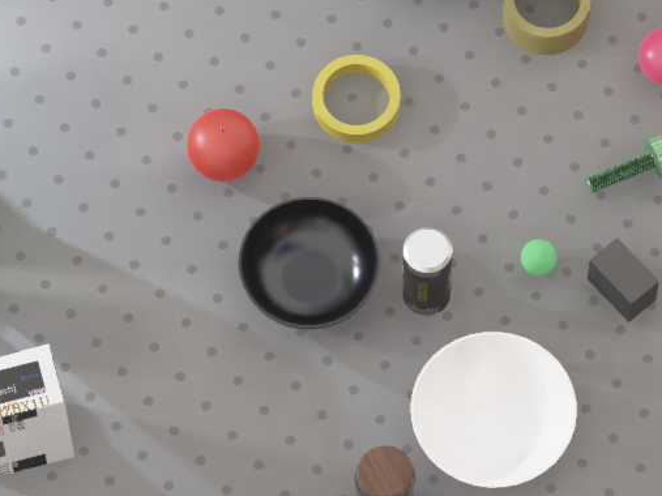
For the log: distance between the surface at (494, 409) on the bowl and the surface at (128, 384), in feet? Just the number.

1.3

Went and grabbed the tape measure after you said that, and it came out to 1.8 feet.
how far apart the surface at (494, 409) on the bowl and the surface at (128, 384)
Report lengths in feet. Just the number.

1.8

